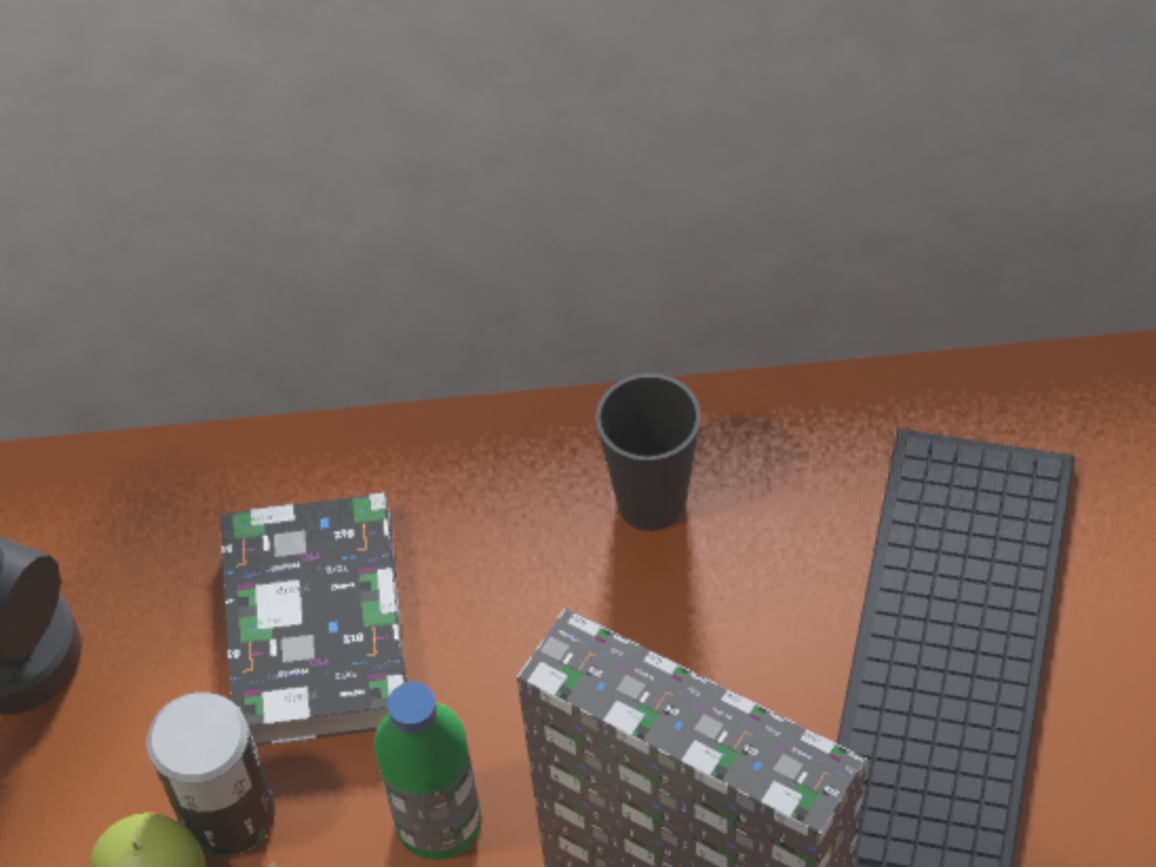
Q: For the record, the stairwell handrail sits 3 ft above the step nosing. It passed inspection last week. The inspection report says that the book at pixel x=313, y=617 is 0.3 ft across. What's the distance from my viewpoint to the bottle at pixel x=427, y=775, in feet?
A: 3.8 ft
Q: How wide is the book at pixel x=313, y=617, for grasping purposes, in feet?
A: 0.3 ft
